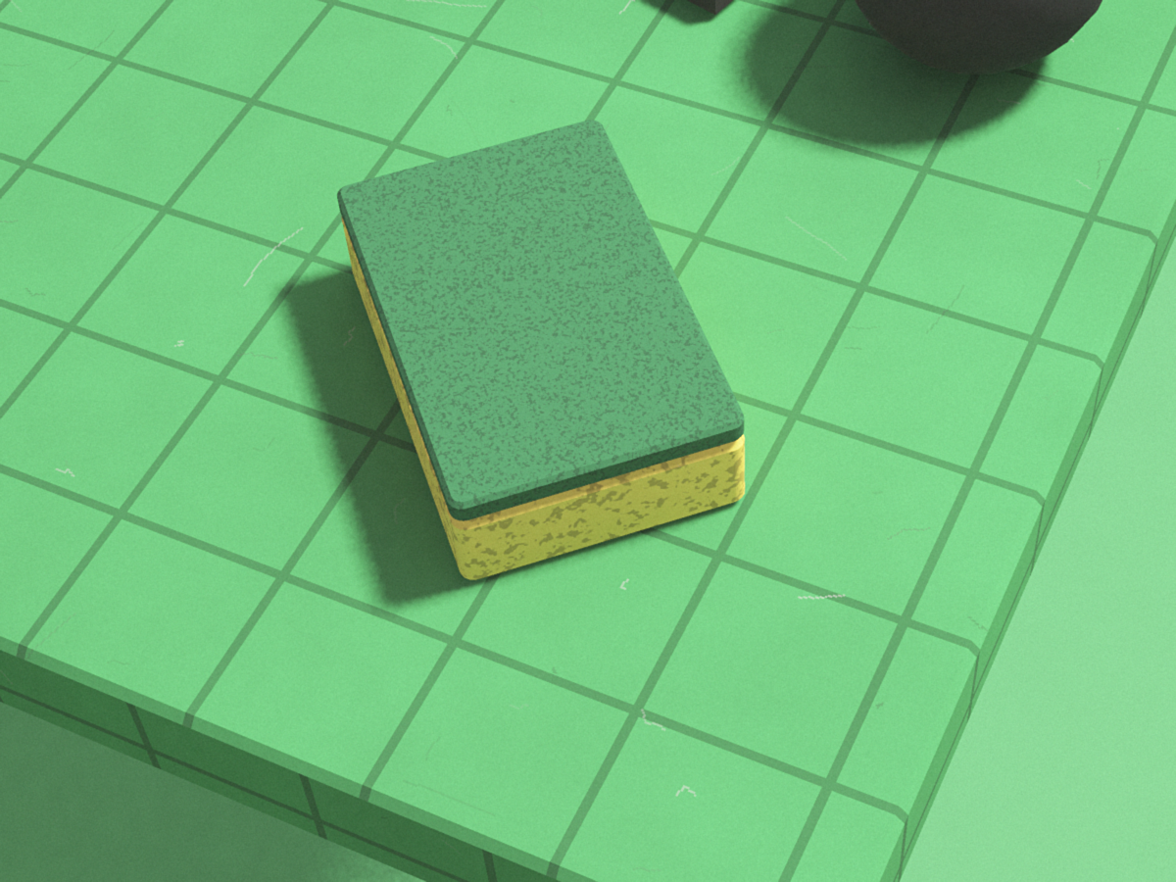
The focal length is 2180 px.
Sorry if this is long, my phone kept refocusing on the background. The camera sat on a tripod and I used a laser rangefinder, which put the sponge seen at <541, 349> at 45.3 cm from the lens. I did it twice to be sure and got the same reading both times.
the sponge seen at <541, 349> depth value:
45.3 cm
